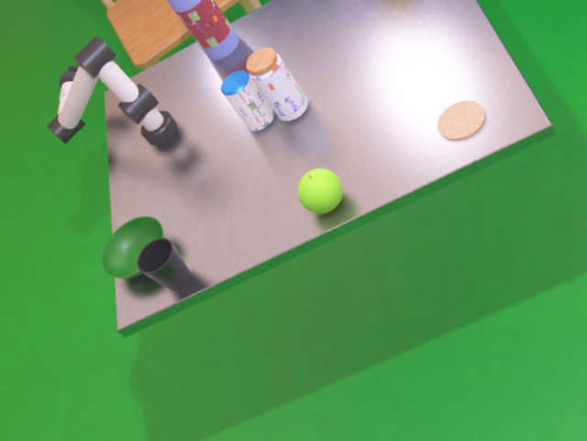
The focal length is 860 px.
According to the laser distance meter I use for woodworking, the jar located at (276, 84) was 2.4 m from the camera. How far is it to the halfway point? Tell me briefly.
Going by the figure you gave, it's 1.2 m.
